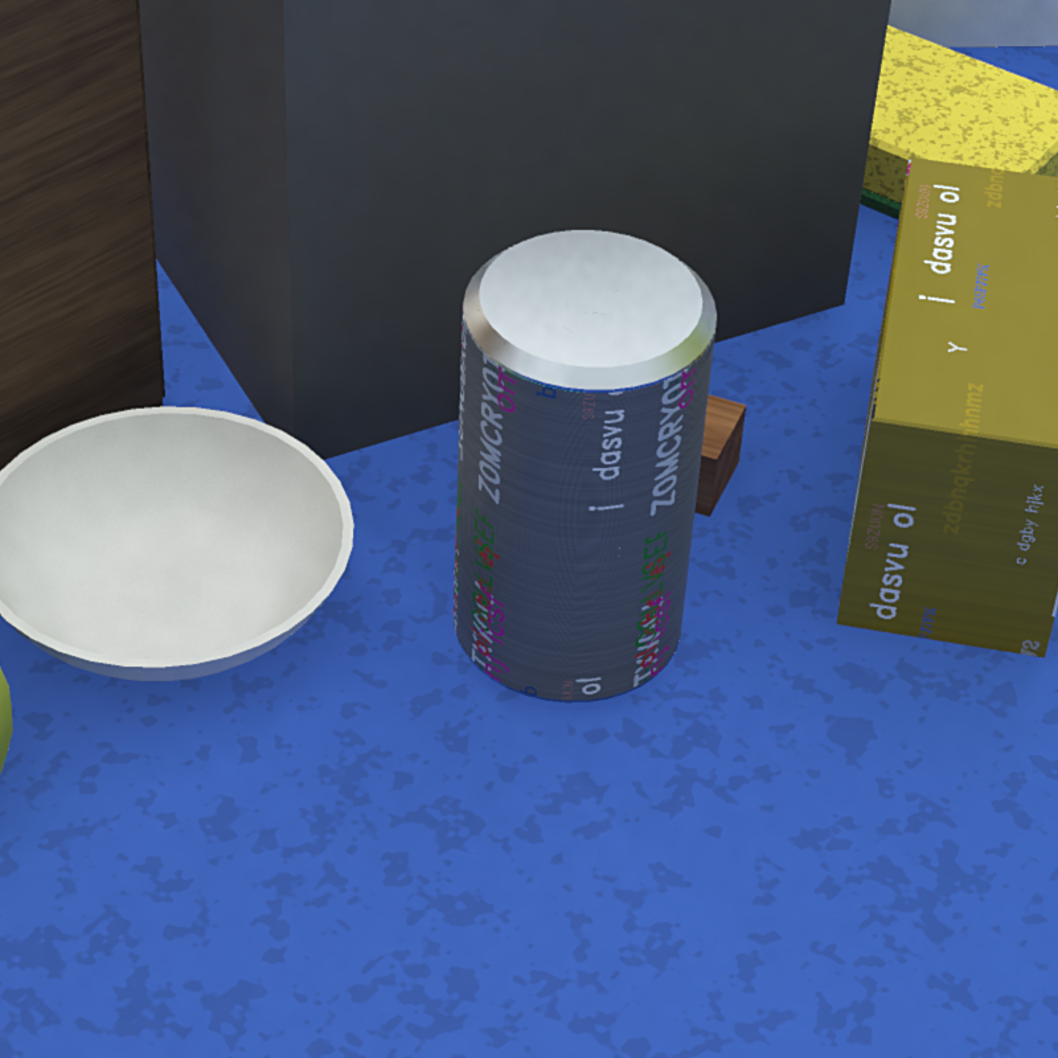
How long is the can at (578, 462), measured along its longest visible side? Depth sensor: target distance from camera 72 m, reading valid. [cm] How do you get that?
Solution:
72 m can't be right, so I'll go by the picture.
Distance ≈ 72.2 cm
Endpoints: (566, 702), (594, 230)
Span in pixels = √((594 − 566)² + (702 − 230)²) = 473 px
Focal length ≈ 2650 px
Real span = distance × span in pixels / focal length = 72.2 × 473 / 2650 = 12.9 cm
